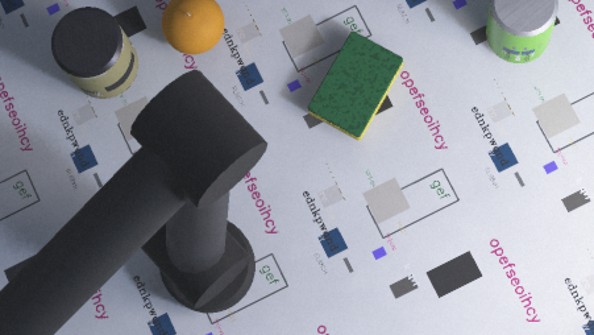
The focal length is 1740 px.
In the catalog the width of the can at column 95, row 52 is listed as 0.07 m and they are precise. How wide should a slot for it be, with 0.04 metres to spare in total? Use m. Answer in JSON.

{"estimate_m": 0.11}

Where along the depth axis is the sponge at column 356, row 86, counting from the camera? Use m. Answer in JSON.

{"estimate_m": 1.79}

